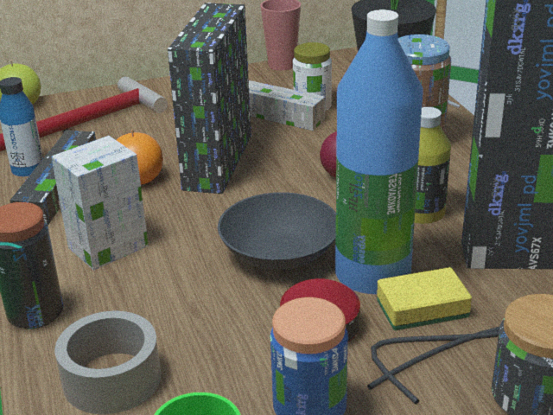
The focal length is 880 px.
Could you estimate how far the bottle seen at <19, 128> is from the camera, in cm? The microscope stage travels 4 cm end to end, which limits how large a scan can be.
120.6 centimetres
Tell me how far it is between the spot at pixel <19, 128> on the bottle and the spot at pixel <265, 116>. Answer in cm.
37.5 centimetres
